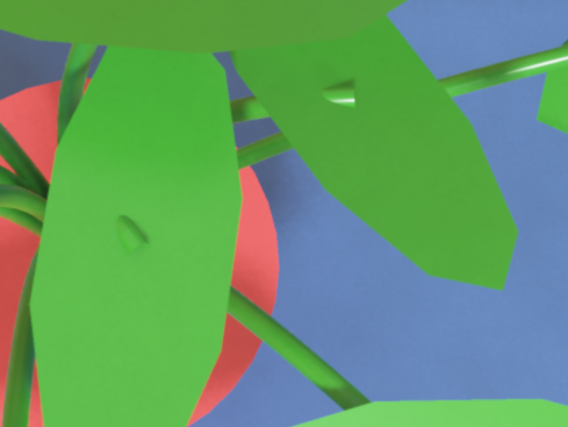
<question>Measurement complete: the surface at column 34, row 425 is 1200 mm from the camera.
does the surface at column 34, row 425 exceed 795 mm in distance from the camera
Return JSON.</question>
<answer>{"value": true}</answer>
